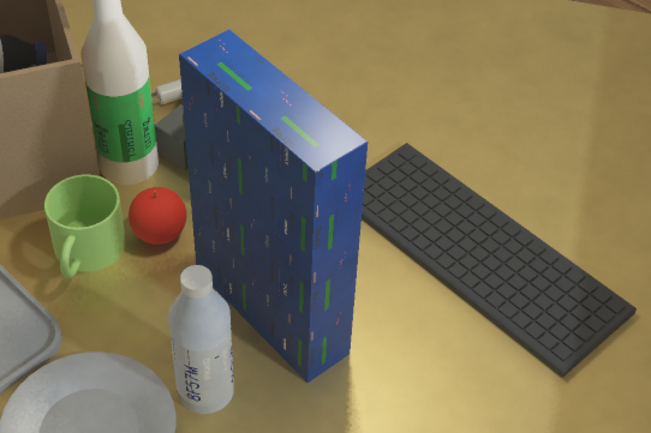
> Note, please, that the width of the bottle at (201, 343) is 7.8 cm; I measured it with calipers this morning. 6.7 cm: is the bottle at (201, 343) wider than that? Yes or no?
yes
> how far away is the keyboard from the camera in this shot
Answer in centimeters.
172.4 cm
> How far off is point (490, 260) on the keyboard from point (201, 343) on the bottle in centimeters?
51.6 cm
